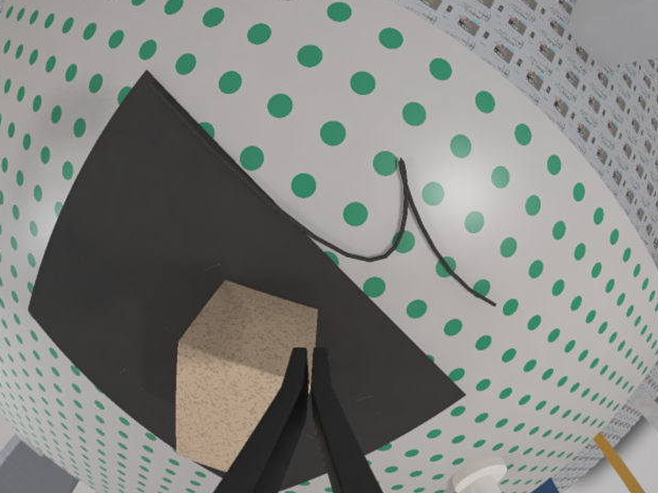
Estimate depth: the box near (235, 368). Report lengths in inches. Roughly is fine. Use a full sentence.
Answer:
The camera is separated from the box near (235, 368) by 6 inches.
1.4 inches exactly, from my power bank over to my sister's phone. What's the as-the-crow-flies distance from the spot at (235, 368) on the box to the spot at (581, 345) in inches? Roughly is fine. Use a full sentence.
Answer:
A string stretched from the spot at (235, 368) on the box to the spot at (581, 345) would measure 16 inches.
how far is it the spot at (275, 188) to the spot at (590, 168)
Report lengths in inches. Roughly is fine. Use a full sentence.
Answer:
The 3D distance between the spot at (275, 188) and the spot at (590, 168) comes to 12 inches.
